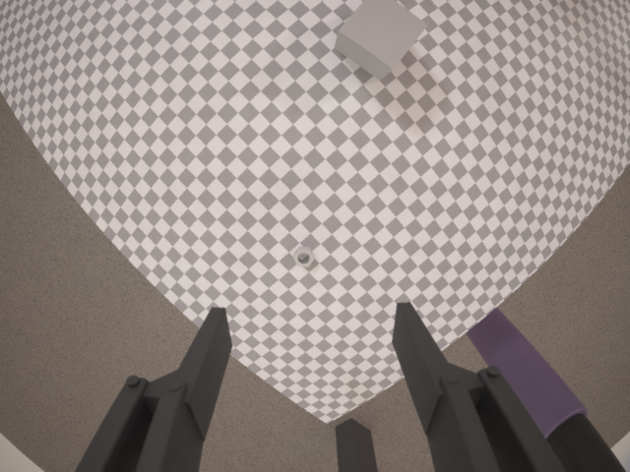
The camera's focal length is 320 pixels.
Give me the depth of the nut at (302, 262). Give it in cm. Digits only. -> 22.6
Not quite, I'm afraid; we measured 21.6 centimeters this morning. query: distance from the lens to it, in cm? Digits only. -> 21.6
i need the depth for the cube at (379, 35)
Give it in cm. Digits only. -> 14.3
